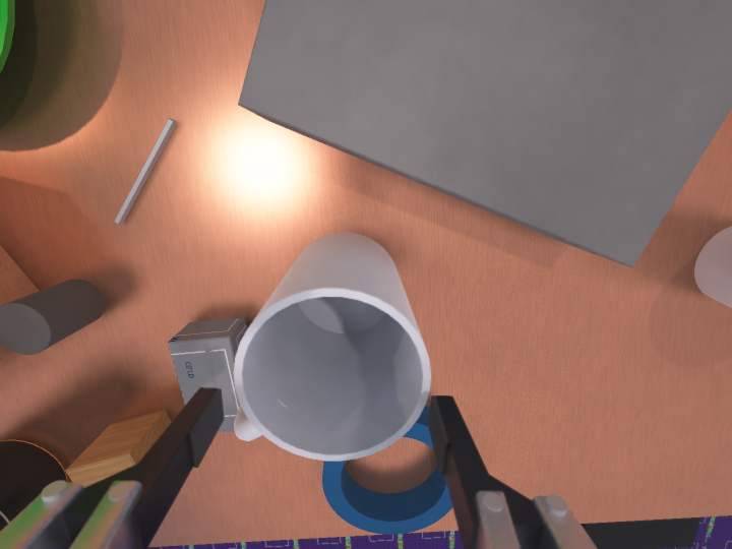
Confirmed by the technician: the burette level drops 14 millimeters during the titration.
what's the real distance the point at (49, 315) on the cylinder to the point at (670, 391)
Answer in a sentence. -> Between the point at (49, 315) on the cylinder and the point at (670, 391), the distance is 411 millimeters.
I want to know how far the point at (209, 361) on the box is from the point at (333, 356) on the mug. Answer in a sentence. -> From the point at (209, 361) on the box to the point at (333, 356) on the mug it is 77 millimeters.
